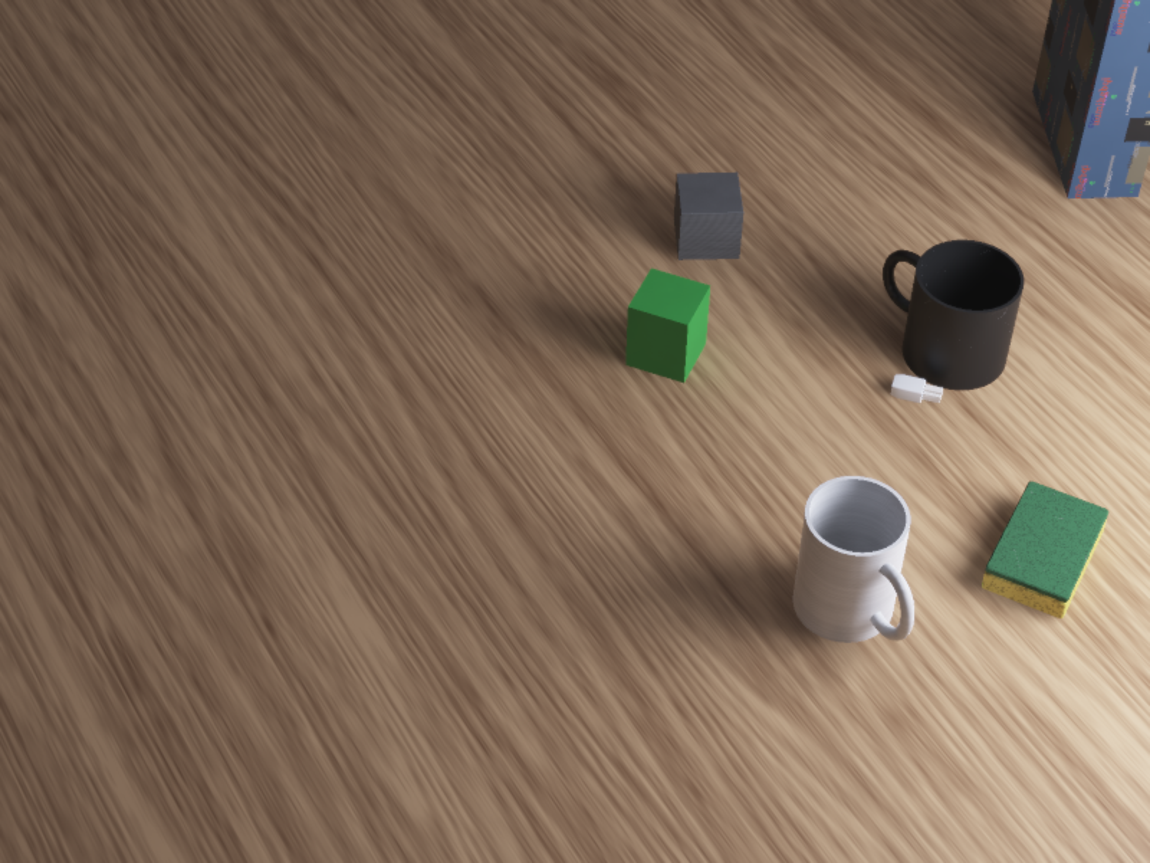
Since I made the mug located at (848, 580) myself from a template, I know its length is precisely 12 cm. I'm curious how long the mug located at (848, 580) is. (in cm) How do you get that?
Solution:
Real size = 12.0 cm (from the question)
So the length is 12.0 cm.
